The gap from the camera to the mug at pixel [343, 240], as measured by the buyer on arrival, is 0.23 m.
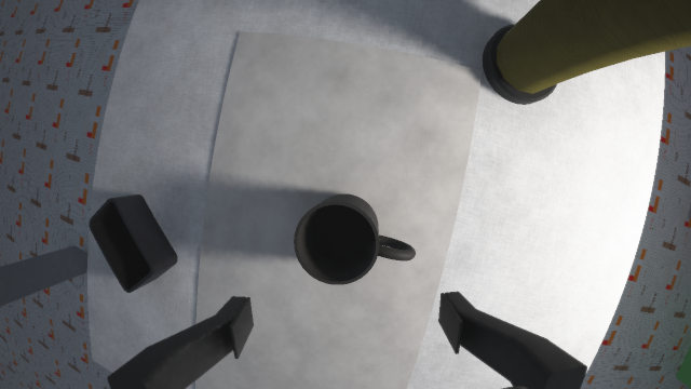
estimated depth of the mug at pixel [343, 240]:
0.23 m.
